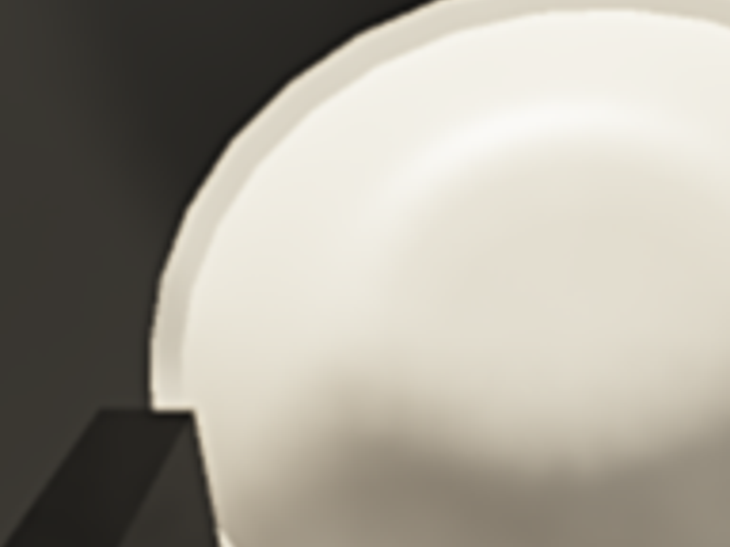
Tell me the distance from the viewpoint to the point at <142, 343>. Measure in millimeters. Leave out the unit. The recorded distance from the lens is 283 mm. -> 283
